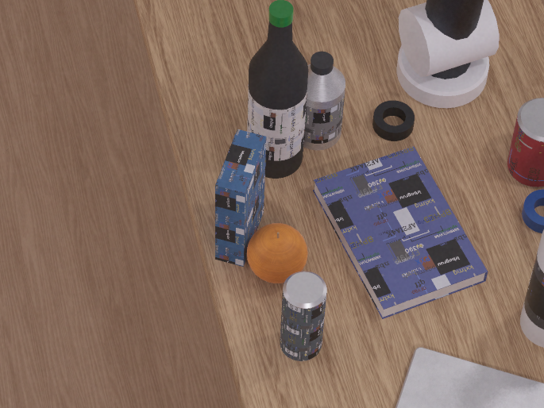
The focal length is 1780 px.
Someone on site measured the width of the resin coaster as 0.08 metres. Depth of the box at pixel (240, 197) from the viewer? 2.18 metres
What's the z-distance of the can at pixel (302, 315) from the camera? 2.13 metres
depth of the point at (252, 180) 2.21 metres
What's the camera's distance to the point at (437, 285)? 2.27 metres
